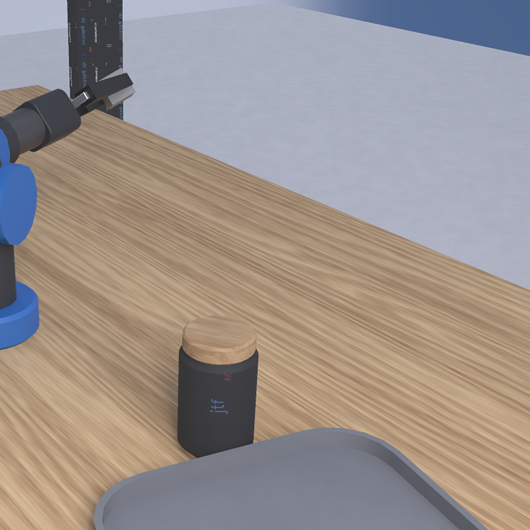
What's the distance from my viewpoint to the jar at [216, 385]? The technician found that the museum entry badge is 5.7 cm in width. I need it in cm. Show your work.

True size ≈ 6.2 cm
Endpoints: (178, 385), (256, 387)
Size in pixels = √((256 - 178)² + (387 - 385)²) = 78 px
Focal length ≈ 960 px
Distance = focal length × true size / size in pixels = 960 × 6.2 / 78 = 76.3 cm
